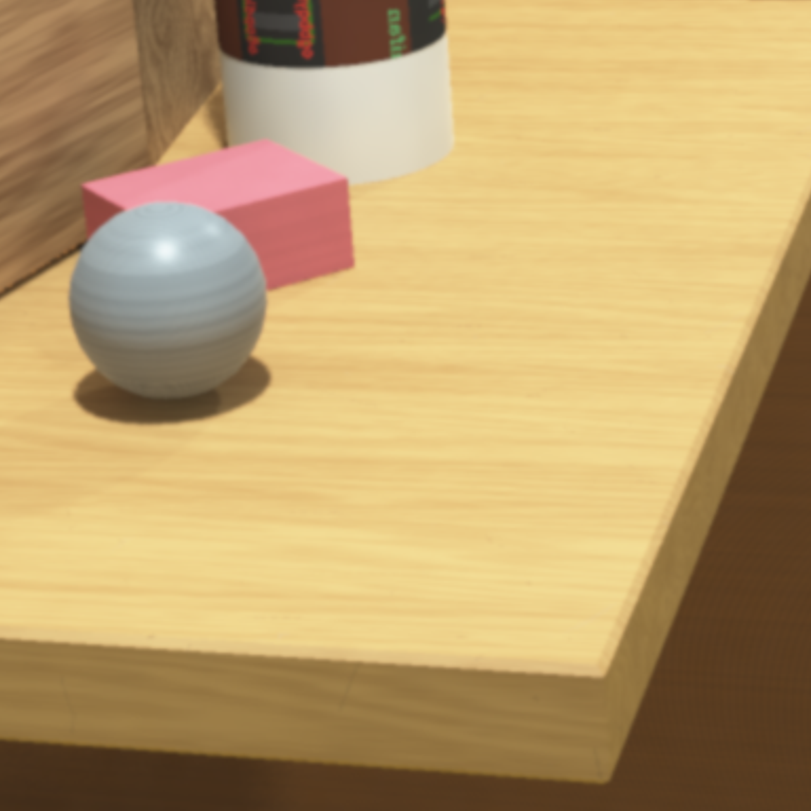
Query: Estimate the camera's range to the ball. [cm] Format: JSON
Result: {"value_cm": 75.4}
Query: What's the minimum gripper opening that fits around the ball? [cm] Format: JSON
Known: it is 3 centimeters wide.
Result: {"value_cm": 3}
